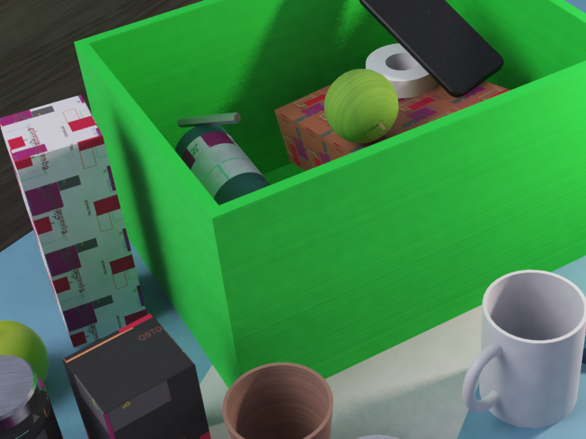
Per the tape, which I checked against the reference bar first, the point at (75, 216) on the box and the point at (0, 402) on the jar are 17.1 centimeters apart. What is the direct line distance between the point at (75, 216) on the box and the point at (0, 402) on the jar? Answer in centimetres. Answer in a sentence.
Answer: Measured in 3D, the distance from the point at (75, 216) on the box to the point at (0, 402) on the jar is 17.1 centimeters.
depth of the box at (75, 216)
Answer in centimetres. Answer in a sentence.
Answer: The box at (75, 216) has a depth from the camera of 76.6 centimeters.
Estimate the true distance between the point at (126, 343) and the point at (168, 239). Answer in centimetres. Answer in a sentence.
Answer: The distance from the point at (126, 343) to the point at (168, 239) is 12.2 centimeters.
